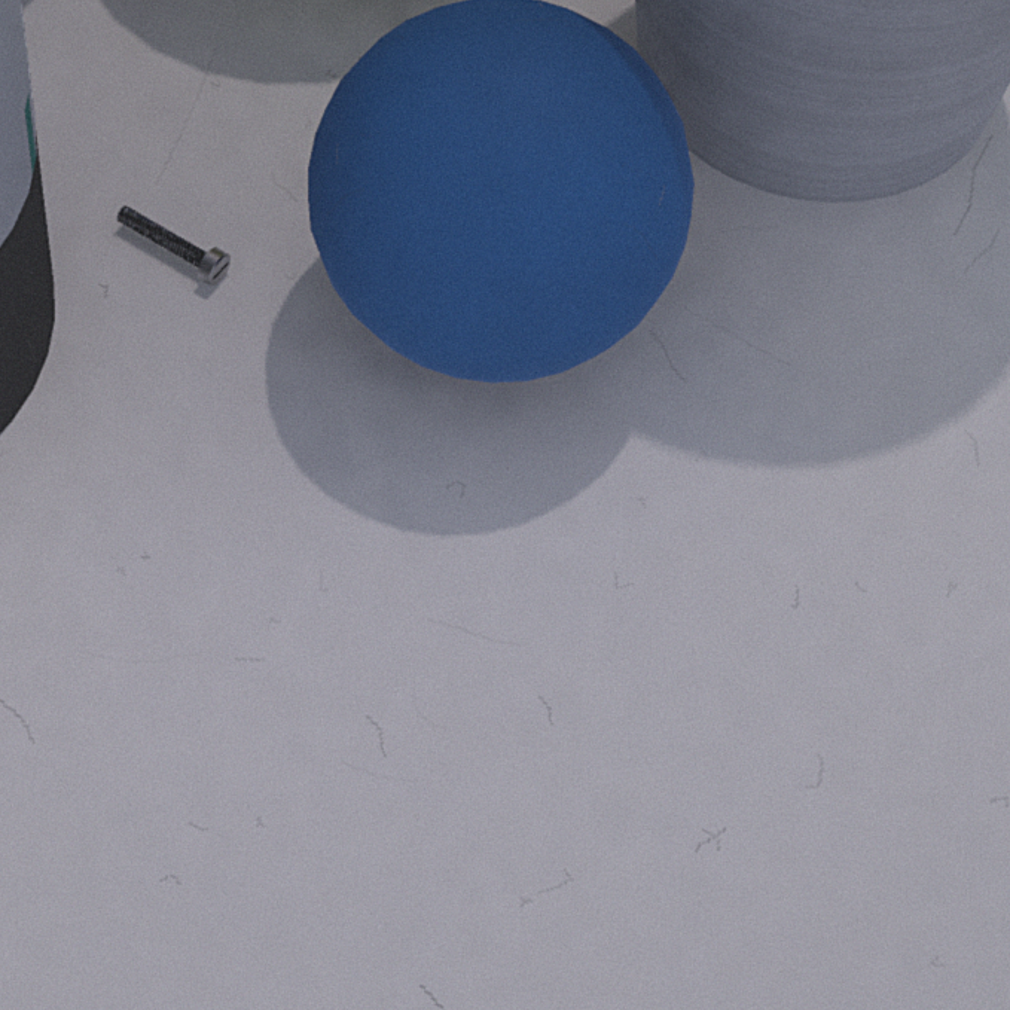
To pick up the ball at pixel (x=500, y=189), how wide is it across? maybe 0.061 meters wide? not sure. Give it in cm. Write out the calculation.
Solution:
Distance from the camera ≈ 38.6 cm
Edges: (365, 325), (637, 53)
Size in pixels = √((637 - 365)² + (325 - 53)²) = 385 px
Focal length ≈ 2690 px
Physical size = distance from the camera × size in pixels / focal length = 38.6 × 385 / 2690 = 5.5 cm
